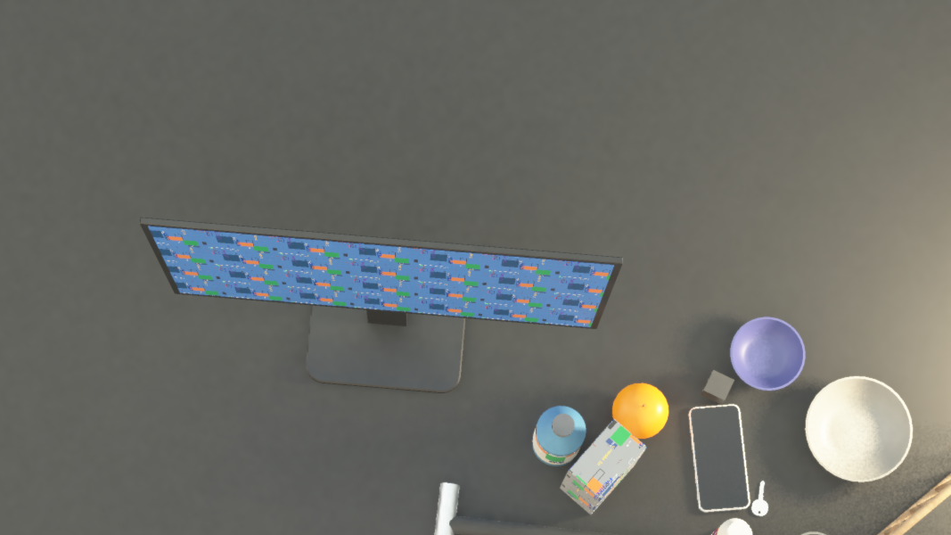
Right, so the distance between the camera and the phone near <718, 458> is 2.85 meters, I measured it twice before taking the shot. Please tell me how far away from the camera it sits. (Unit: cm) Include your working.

Distance = 285.0 cm (your figure)
No estimate is needed, so the answer is 285.0 cm.
